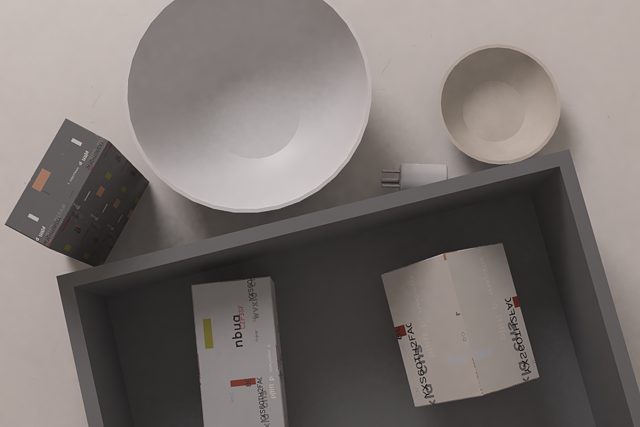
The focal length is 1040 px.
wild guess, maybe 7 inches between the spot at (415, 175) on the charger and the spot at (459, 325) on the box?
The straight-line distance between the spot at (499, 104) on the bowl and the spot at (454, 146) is 2.1 inches.
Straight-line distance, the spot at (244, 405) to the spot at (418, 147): 10.8 inches.
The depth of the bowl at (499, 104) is 36.2 inches.
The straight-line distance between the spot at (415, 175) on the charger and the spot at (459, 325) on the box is 5.8 inches.
